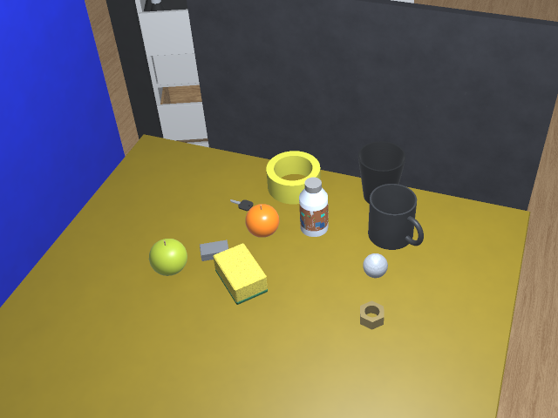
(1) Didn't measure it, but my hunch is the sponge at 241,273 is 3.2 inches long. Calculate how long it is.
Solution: 3.8 inches.
